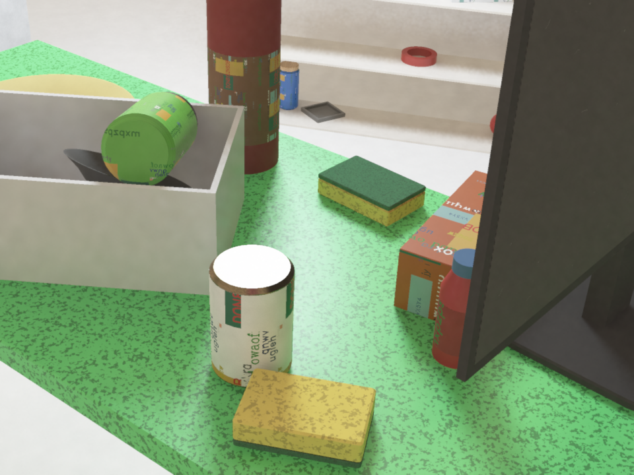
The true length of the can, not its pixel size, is 11.3cm.
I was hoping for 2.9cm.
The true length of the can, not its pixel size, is 11.3cm.
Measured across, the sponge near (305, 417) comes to 7.2cm.
